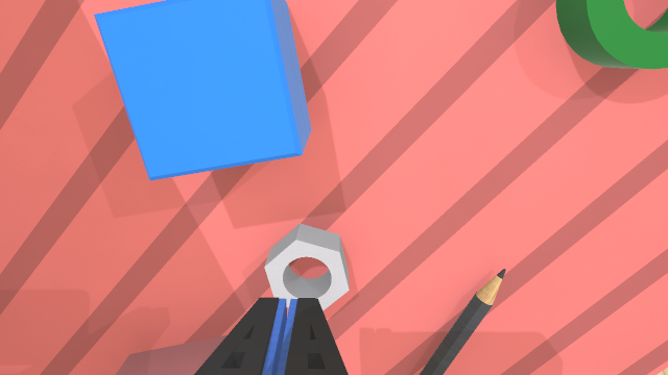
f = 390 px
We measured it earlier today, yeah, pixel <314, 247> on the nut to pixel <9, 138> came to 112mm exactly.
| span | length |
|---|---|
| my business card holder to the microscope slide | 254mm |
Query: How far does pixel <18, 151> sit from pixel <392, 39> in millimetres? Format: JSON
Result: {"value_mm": 134}
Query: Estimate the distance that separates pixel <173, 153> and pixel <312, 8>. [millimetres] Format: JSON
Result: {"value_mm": 63}
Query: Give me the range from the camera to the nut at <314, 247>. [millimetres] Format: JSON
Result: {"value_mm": 133}
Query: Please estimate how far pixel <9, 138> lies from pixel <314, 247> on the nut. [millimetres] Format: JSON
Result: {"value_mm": 112}
